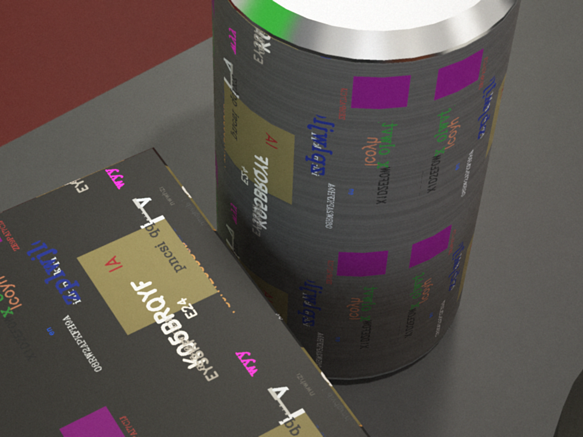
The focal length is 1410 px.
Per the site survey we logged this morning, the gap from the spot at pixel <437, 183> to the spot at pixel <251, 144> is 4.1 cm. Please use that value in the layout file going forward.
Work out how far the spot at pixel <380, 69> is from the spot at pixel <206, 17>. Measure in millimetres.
1100
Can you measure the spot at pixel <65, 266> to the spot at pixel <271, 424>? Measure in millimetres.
56
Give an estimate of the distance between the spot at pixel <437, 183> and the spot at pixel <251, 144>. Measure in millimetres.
41
